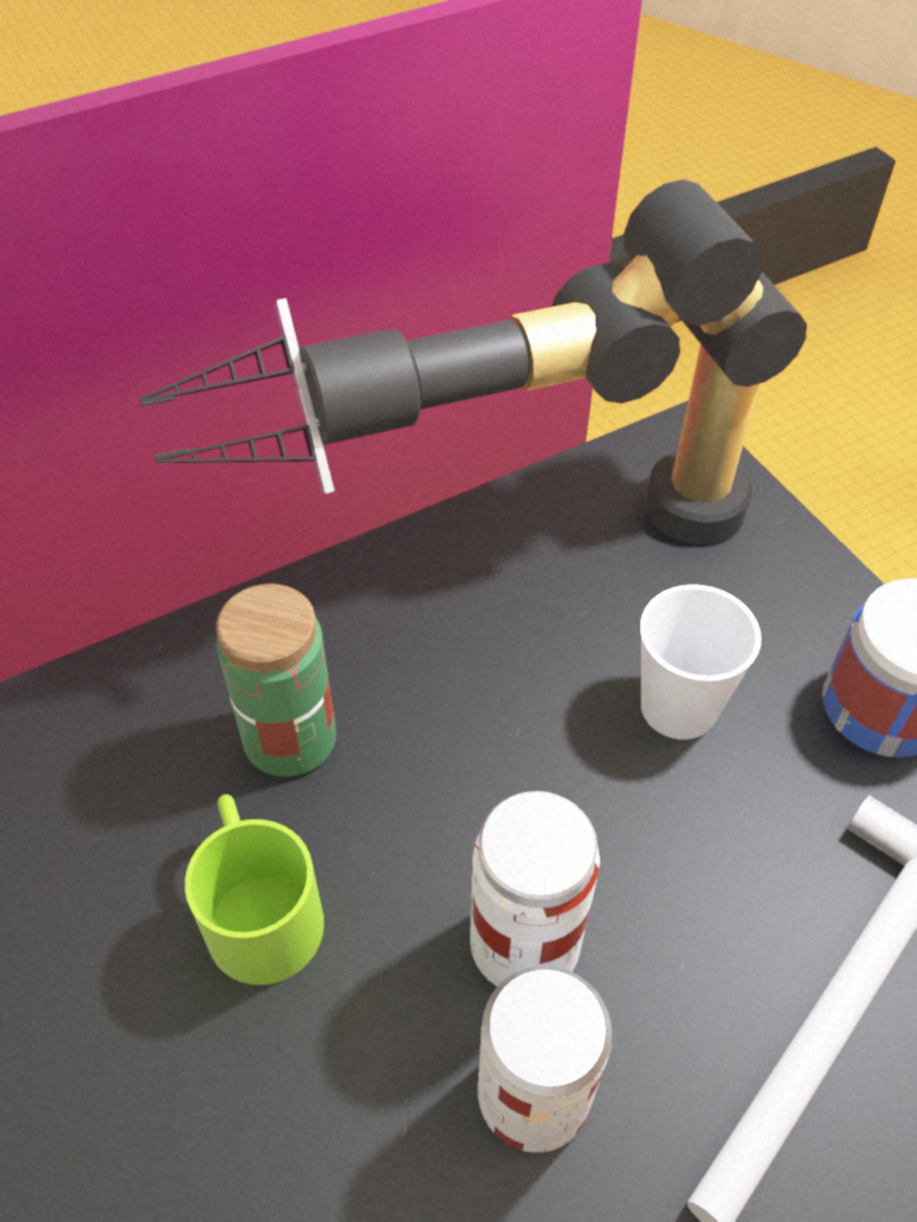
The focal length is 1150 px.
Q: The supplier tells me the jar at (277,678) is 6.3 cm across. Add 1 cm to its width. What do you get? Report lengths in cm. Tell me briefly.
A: That would be 7.3 cm.
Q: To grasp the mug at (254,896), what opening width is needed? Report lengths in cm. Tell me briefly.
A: The true width of the mug at (254,896) is 9.6 cm.
